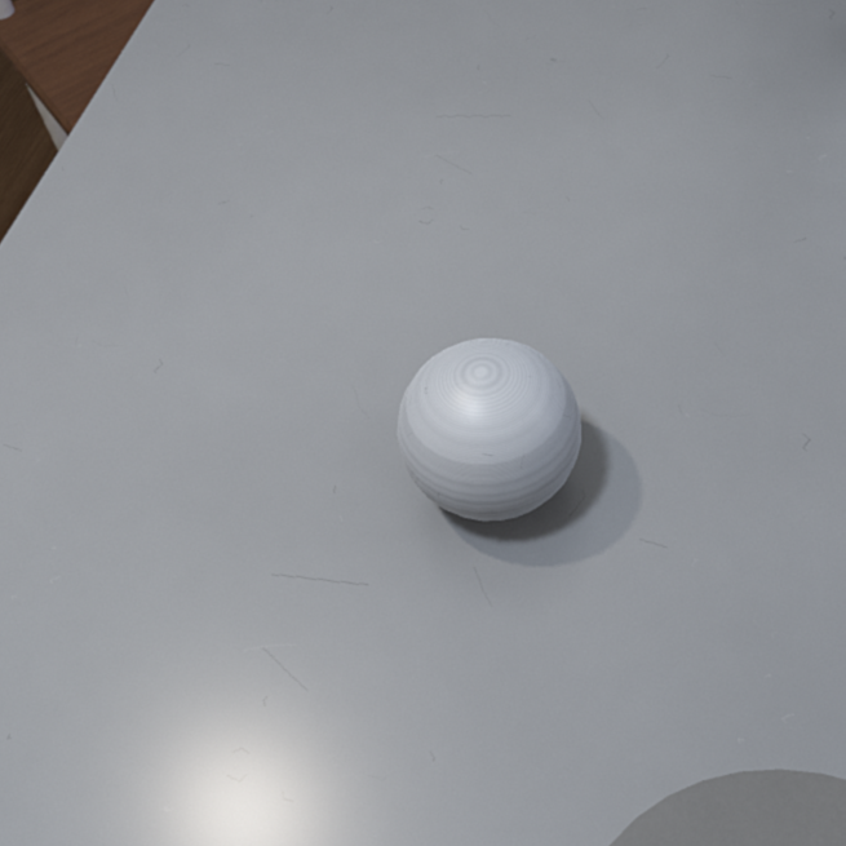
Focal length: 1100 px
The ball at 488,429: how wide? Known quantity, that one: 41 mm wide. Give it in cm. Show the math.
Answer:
Physical size = 4.1 cm (from the question)
There's nothing to calculate: the width is 4.1 cm.
